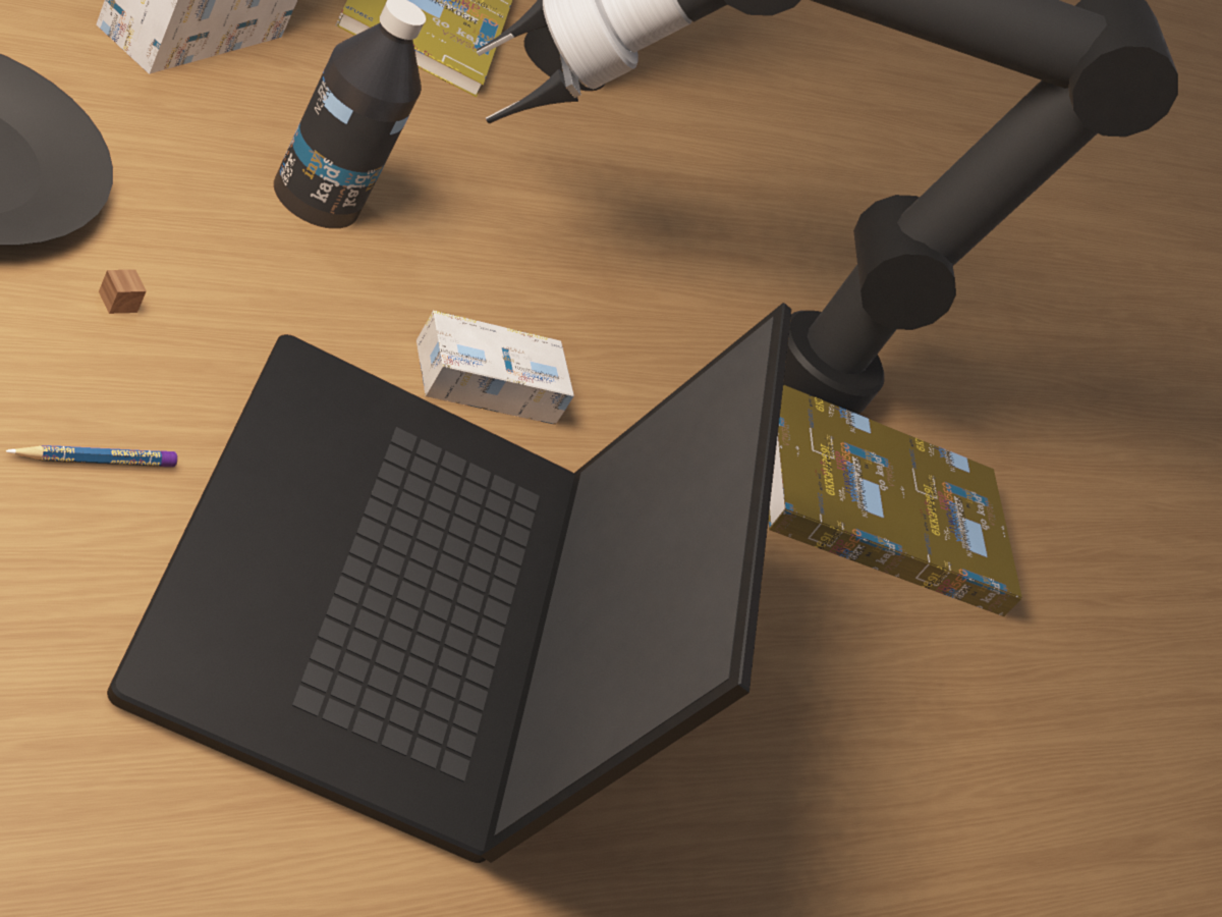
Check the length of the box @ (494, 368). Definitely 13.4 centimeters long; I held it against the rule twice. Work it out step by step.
Real size = 13.4 cm (as stated)
No estimate is needed, so the answer is 13.4 cm.
